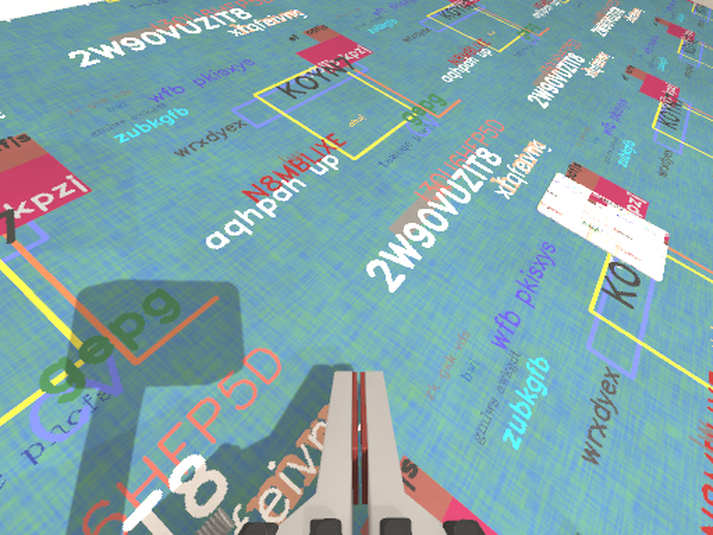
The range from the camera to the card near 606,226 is 0.234 meters.
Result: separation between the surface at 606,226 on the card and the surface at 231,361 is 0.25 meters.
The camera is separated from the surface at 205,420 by 0.13 meters.
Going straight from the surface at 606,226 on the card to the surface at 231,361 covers 0.25 meters.
